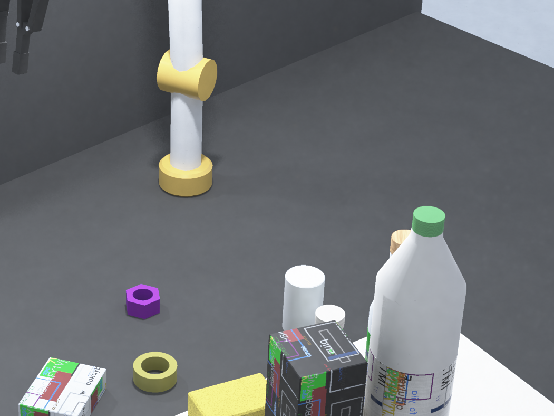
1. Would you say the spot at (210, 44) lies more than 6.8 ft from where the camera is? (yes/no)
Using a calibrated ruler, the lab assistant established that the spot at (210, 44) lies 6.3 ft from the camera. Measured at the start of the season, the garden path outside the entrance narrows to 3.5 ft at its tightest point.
no
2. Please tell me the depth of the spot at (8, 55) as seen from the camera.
5.5 ft
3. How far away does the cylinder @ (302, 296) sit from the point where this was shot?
4.9 ft
